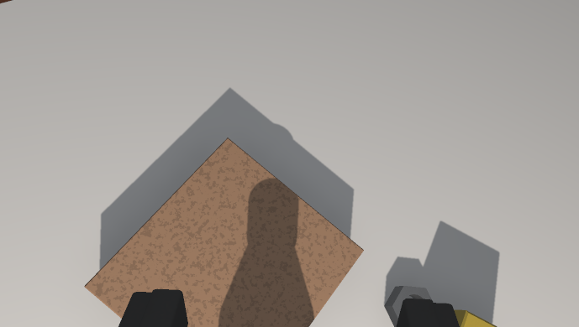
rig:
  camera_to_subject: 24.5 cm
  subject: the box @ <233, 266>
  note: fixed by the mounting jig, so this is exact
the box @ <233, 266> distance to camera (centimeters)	24.5
